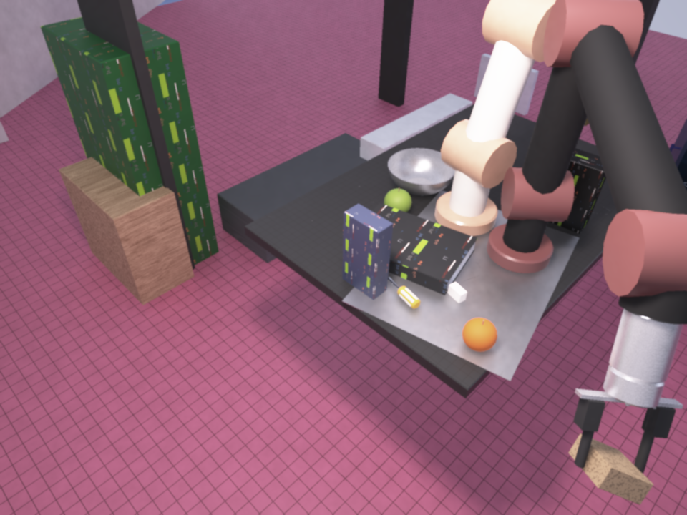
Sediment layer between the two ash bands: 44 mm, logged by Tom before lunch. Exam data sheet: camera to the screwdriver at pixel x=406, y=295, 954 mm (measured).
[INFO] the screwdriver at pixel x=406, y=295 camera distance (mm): 954
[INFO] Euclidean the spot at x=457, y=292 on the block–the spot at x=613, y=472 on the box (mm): 419
